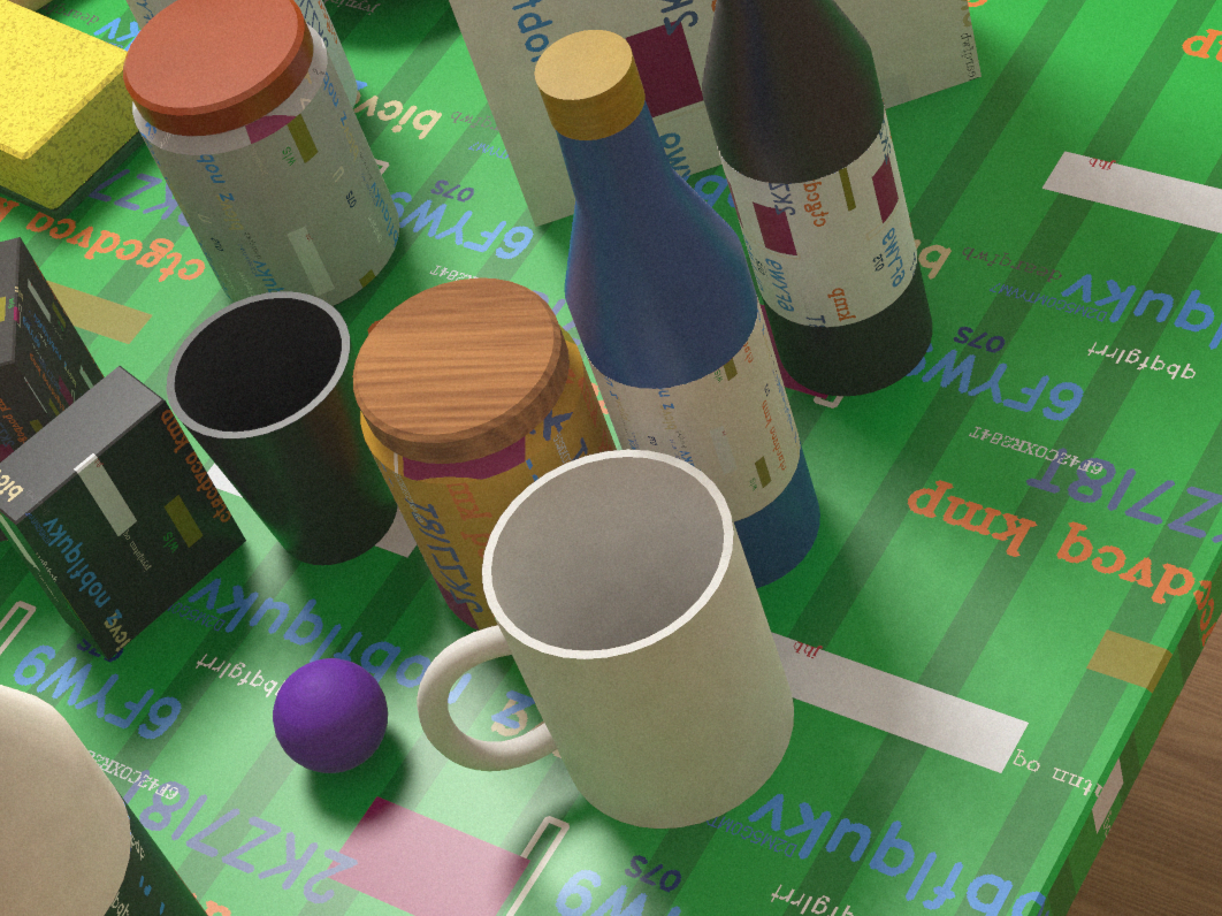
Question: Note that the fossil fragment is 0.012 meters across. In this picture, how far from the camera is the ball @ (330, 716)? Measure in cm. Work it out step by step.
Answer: Real size ≈ 3.9 cm
Edges: (273, 715), (387, 715)
Size in the image = 387 − 273 = 114 px
Focal length ≈ 2640 px
Depth = focal length × real size / size in the image = 2640 × 3.9 / 114 = 90.3 cm
